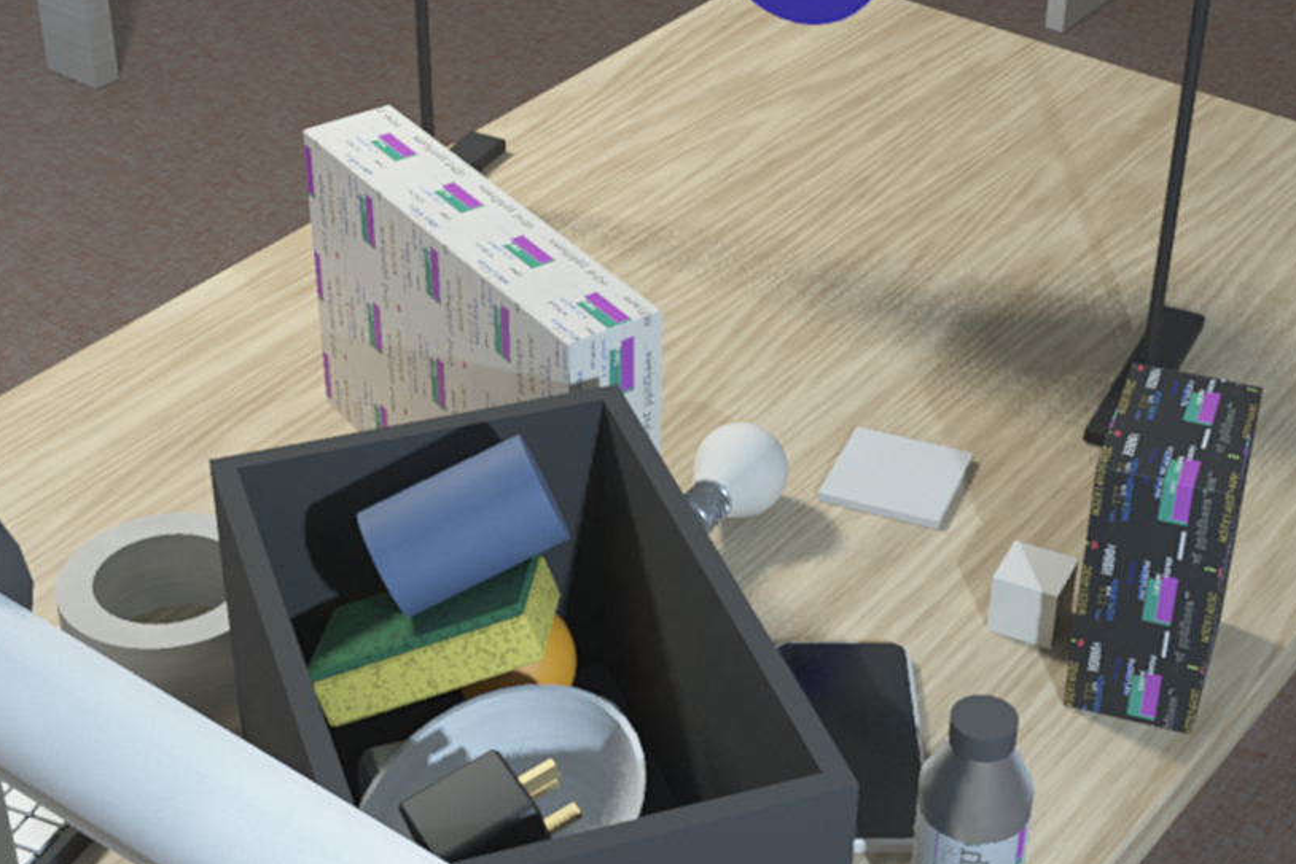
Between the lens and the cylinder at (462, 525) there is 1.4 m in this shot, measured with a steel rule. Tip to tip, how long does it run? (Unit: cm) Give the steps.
Depth ≈ 140.0 cm, as given
Opposite edges: (377, 568), (546, 485)
Apparent size = √((546 - 377)² + (568 - 485)²) = 188 px
Focal length ≈ 2370 px
True size = depth × apparent size / focal length = 140.0 × 188 / 2370 = 11.1 cm
